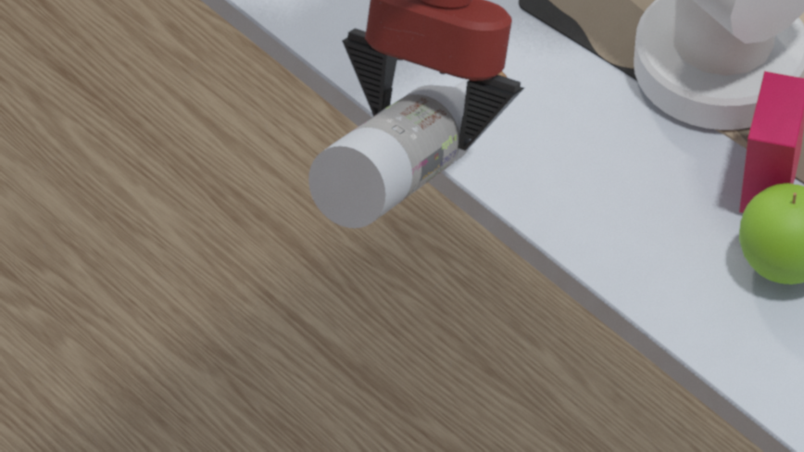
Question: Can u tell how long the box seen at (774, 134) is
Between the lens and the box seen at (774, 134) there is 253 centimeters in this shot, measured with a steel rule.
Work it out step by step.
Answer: Depth = 253.0 cm (as stated)
Endpoints: (768, 187), (784, 74)
Size in the image = sqrt((784 - 768)^2 + (187 - 74)^2) = 114 px
Focal length ≈ 3390 px
Real size = depth * size in the image / focal length = 253.0 * 114 / 3390 = 8.5 cm
